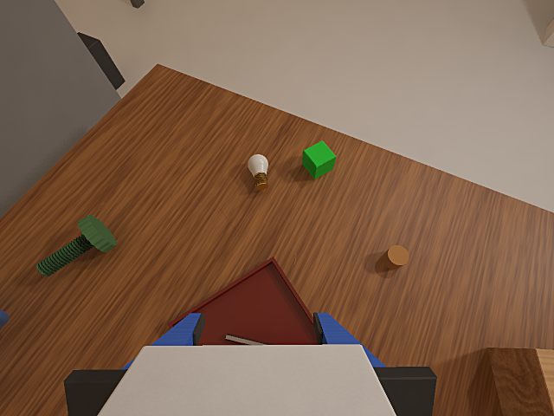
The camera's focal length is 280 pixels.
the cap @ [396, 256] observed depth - 256 millimeters
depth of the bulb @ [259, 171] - 297 millimeters
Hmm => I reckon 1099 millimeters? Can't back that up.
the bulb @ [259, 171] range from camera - 297 millimeters
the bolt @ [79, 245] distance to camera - 262 millimeters
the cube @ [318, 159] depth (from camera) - 293 millimeters
